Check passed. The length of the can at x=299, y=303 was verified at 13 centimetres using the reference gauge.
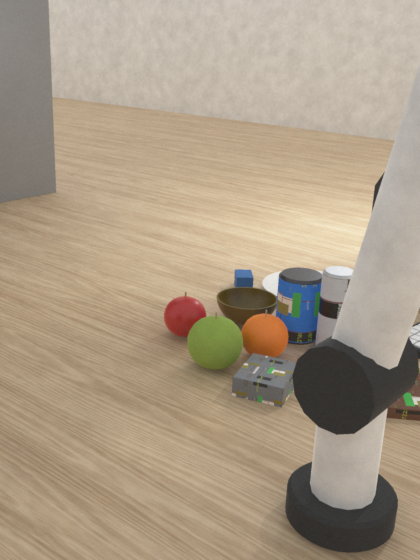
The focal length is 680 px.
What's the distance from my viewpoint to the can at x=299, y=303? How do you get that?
Actual size = 13.0 cm, as given
Edge pixels: (293, 344), (301, 267)
Size in the image = √((301 - 293)² + (344 - 267)²) = 77 px
Depth = focal length × actual size / size in the image = 680 × 13.0 / 77 = 114.8 cm
